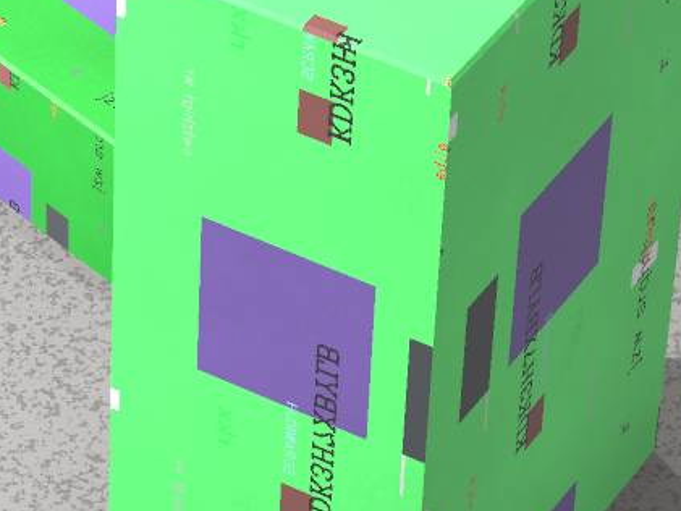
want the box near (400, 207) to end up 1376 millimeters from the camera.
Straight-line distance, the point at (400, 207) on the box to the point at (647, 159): 90 millimeters.
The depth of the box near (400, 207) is 766 millimeters.
